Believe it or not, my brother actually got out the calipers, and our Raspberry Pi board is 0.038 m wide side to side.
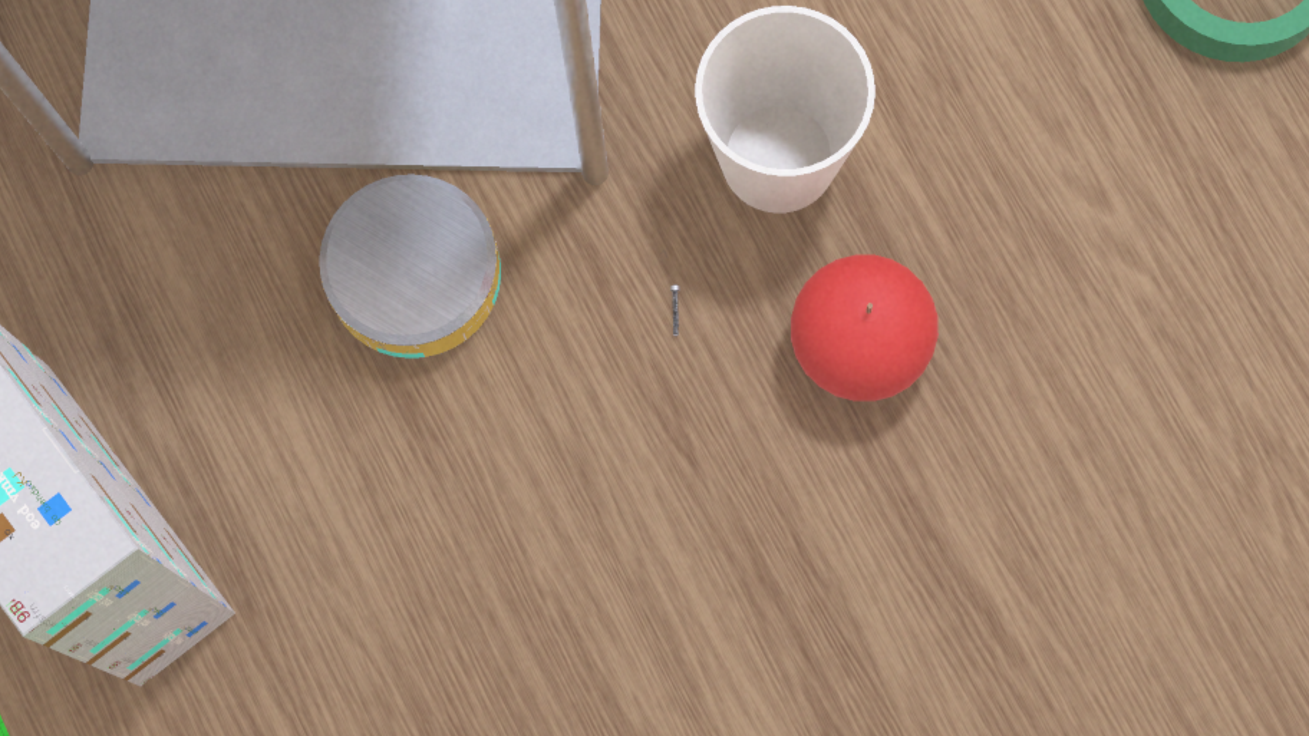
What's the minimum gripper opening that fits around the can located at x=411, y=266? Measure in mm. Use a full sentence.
In reality, the can located at x=411, y=266 is 84 mm wide.

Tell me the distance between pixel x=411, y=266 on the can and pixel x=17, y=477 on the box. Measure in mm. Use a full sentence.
The Euclidean distance from pixel x=411, y=266 on the can to pixel x=17, y=477 on the box measures 253 mm.

